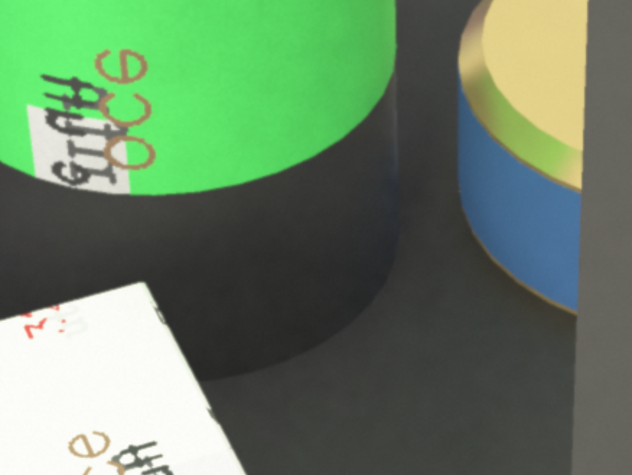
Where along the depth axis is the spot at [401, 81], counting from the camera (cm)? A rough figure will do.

50 centimeters or so.

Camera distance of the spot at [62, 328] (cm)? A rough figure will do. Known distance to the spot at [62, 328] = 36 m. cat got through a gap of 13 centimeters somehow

I think there's been a mix-up: it looks like 36 centimeters, not 36 m.

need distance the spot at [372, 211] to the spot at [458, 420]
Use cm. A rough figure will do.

Around 4 centimeters.

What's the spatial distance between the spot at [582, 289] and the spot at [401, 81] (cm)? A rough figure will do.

It comes to 22 centimeters.

